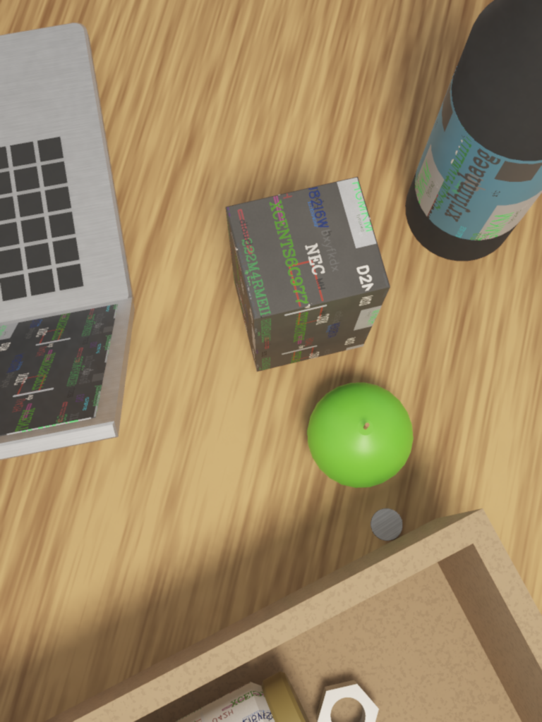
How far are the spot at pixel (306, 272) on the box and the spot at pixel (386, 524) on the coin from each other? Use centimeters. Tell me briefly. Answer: About 18.6 cm, straight-line.
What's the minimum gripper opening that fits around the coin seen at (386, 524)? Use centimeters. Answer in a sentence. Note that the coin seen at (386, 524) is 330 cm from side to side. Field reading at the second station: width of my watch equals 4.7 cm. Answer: About 2 cm, going by the photo. Is 330 cm a typo?
